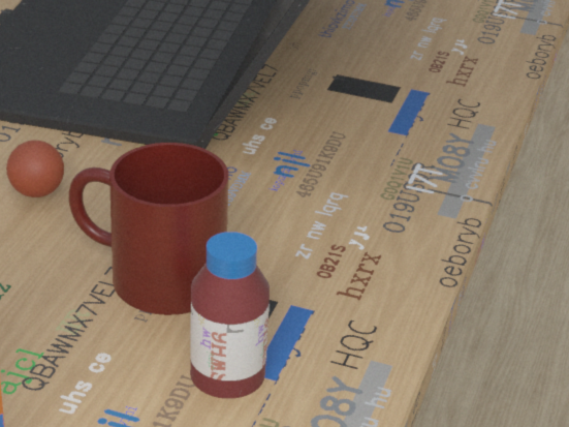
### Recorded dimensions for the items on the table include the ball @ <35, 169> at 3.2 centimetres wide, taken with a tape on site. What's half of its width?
1.6 centimetres

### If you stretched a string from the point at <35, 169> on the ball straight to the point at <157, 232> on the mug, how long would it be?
~12.4 centimetres

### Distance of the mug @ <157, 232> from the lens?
~67.1 centimetres

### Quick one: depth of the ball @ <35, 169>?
~76.5 centimetres

